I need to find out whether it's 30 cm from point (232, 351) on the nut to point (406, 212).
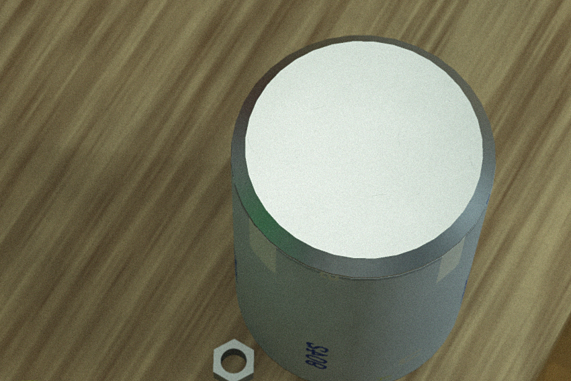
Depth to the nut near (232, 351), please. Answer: roughly 65 cm
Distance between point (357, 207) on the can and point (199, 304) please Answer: roughly 12 cm
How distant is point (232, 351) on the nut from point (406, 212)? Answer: roughly 11.7 cm
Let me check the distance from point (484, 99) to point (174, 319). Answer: roughly 13.1 cm
